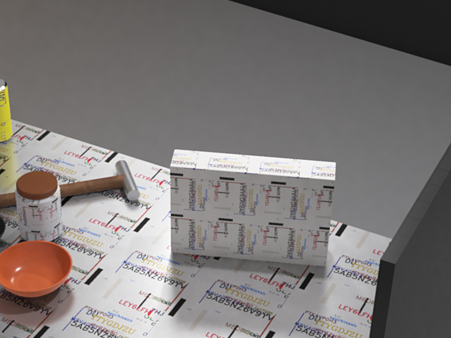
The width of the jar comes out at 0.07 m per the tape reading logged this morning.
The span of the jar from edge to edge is 0.07 m.
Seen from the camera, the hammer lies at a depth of 1.83 m.
